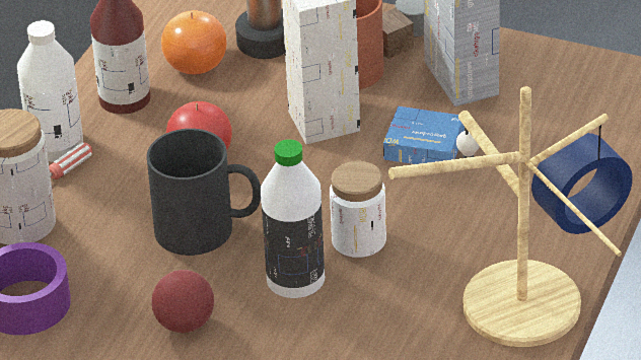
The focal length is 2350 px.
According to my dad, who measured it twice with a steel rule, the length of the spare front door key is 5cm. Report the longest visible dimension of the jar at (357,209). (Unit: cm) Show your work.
Depth: about 263.3 cm
Edge pixels: (356, 161), (359, 256)
Size in the image = sqrt((359 - 356)^2 + (256 - 161)^2) = 95 px
Real size = depth * size in the image / focal length = 263.3 * 95 / 2350 = 10.6 cm
